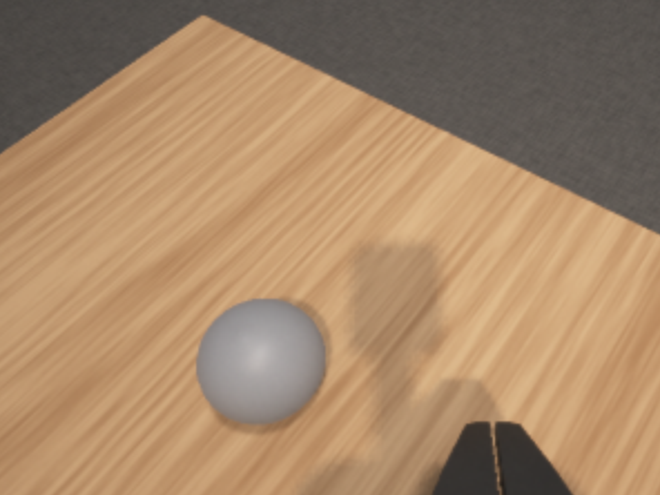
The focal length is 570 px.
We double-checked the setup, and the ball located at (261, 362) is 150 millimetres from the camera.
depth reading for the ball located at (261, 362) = 150 millimetres
